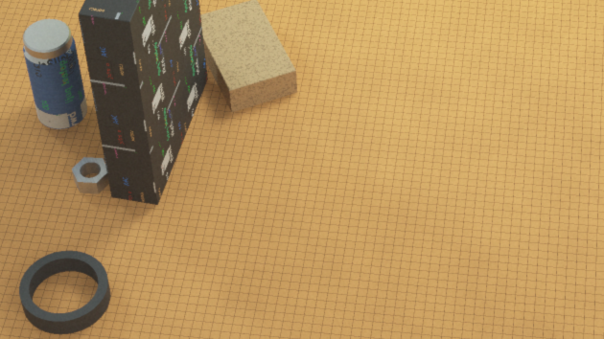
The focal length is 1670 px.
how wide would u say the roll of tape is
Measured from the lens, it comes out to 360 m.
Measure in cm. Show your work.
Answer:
360 m can't be right, so I'll go by the picture.
Depth ≈ 183.0 cm
Opposite edges: (19, 292), (109, 292)
Apparent span = 109 - 19 = 90 px
Actual span = depth × apparent span / focal length = 183.0 × 90 / 1670 = 9.9 cm
